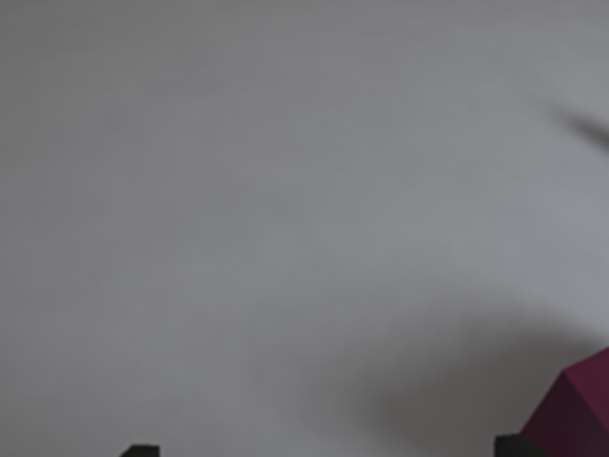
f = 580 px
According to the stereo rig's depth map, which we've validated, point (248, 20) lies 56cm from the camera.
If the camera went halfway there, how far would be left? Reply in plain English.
It works out to 28cm.

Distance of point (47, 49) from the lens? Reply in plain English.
That's 50.7cm.

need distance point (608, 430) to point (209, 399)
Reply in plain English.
I get 16.7cm.

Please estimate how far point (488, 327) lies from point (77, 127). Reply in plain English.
I get 31.5cm.

